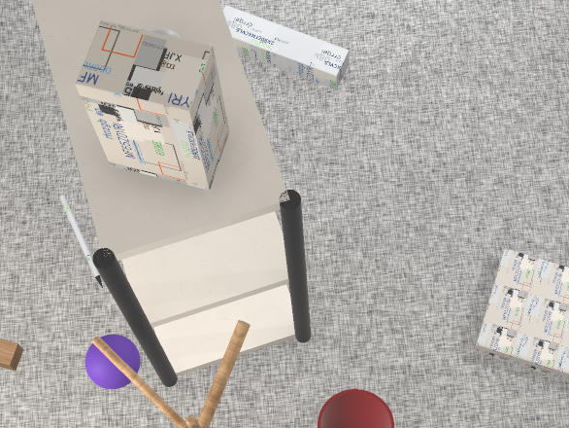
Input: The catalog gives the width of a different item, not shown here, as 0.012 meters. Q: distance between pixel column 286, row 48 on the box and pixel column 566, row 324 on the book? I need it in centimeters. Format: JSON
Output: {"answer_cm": 52.9}
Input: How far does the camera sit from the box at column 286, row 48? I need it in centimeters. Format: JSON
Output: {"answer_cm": 157.7}
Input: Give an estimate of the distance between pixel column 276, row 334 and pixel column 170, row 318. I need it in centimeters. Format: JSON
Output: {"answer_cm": 23.5}
